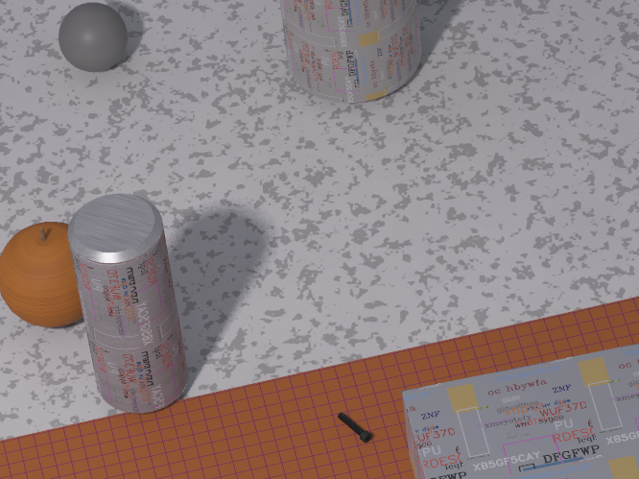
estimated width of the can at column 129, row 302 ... 0.05 m
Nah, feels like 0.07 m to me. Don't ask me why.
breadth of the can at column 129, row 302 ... 0.05 m
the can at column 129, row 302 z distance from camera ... 2.38 m
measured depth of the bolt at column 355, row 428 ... 2.42 m
